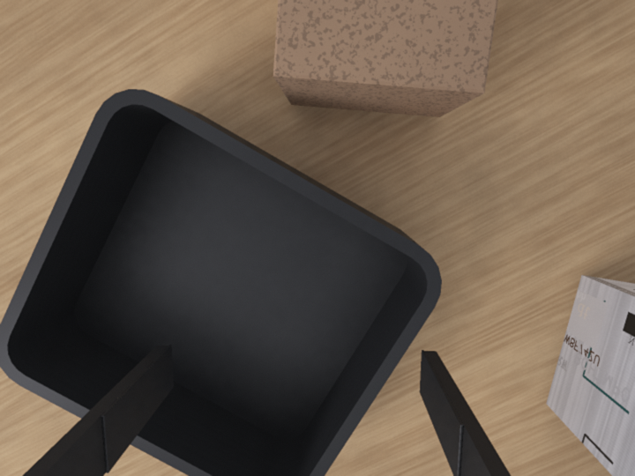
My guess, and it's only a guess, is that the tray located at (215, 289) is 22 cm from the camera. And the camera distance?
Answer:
18.8 cm
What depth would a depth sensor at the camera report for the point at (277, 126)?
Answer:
17.8 cm
